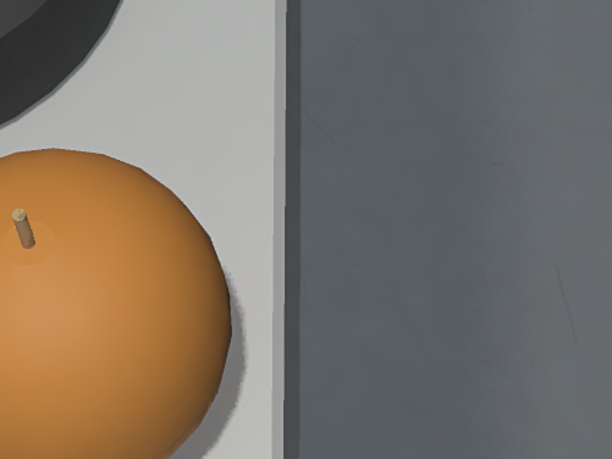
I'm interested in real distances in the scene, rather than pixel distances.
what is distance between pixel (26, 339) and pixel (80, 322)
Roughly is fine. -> 1 centimetre
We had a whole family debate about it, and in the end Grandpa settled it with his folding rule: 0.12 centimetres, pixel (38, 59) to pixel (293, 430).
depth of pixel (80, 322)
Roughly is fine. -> 76 centimetres
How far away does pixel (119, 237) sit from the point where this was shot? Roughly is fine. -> 77 centimetres
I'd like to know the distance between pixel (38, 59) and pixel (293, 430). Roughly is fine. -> Roughly 9 centimetres. The 0.12 centimetres figure must have the wrong number or unit.
